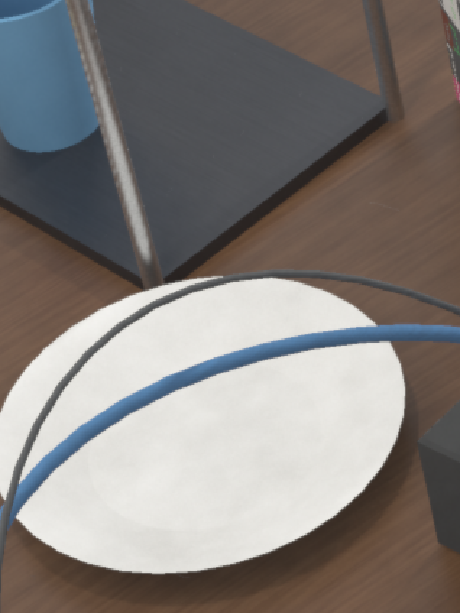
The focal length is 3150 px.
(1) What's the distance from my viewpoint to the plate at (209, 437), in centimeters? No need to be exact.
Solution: about 151 cm
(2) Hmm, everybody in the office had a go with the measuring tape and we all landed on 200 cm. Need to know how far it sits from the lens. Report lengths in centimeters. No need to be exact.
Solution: 200 cm
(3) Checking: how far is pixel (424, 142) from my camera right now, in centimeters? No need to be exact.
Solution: about 219 cm
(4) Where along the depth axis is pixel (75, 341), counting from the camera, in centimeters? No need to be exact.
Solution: about 206 cm
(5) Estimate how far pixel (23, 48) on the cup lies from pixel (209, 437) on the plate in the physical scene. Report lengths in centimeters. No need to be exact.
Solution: about 33 cm
